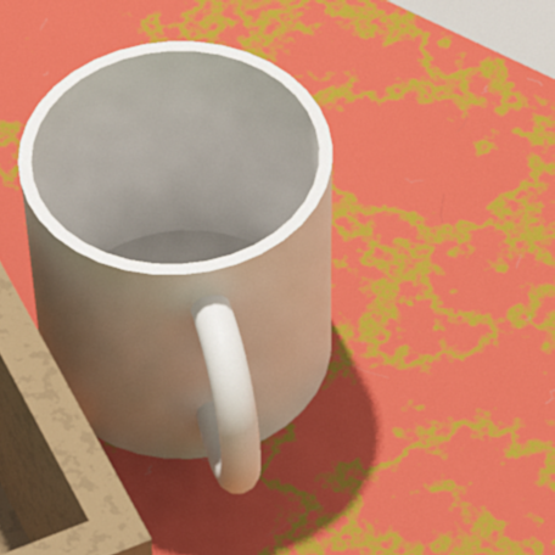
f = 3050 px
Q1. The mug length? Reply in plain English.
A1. About 10.8 centimeters.

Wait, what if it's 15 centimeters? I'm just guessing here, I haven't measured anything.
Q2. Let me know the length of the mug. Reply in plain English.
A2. I'd put the mug at 10.8 centimeters.

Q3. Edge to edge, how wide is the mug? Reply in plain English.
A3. 7.7 centimeters, roughly.

